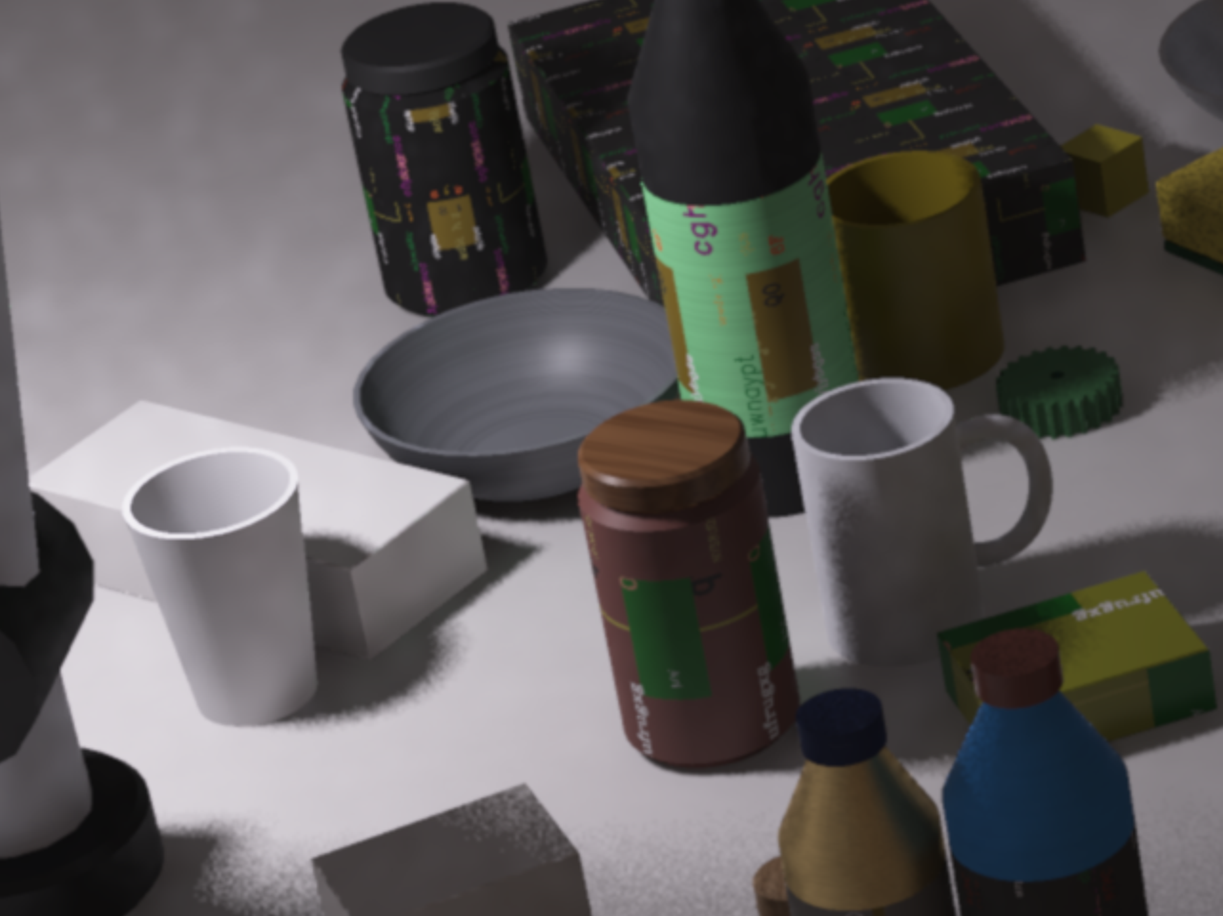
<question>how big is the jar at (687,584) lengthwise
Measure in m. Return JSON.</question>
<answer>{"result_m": 0.14}</answer>
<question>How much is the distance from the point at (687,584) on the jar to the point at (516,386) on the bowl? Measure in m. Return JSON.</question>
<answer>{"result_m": 0.35}</answer>
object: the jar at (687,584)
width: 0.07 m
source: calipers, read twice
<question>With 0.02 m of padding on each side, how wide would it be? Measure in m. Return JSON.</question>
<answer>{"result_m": 0.11}</answer>
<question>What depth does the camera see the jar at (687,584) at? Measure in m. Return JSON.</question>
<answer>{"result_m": 2.04}</answer>
